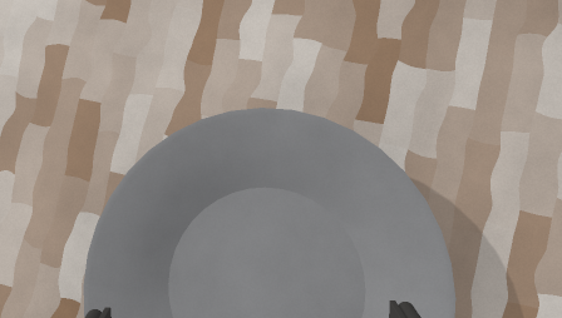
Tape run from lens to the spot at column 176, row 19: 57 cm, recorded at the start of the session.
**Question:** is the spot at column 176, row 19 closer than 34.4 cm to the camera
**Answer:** nope

